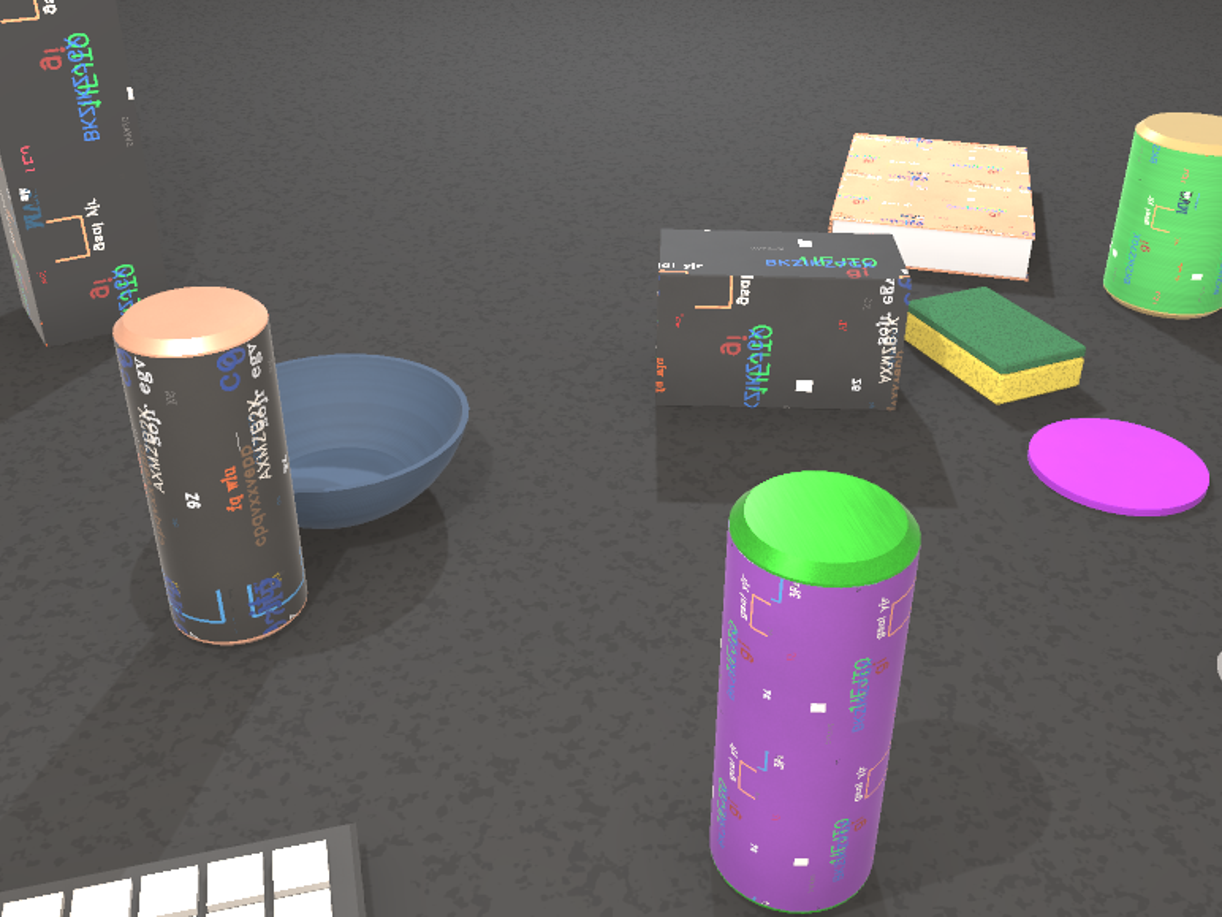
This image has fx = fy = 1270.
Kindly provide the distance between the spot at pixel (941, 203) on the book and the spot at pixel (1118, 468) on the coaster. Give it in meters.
~0.3 m
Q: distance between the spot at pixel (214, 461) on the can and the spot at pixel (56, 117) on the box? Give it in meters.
~0.317 m
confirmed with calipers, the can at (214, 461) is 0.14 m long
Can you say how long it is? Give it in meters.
0.14 m
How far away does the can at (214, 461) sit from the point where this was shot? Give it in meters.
~0.463 m
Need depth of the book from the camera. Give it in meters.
~0.88 m
